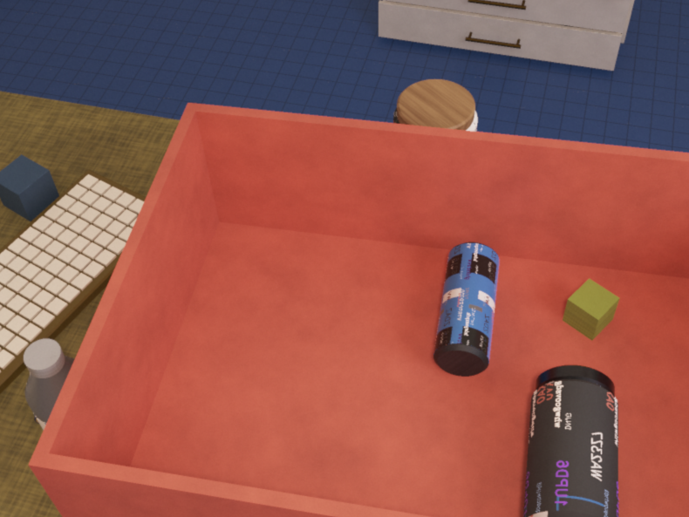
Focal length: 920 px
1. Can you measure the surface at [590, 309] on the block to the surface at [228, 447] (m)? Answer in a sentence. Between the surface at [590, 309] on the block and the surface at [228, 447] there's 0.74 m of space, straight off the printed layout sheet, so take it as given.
Measured in 3D, the distance from the surface at [590, 309] on the block to the surface at [228, 447] is 0.74 m.
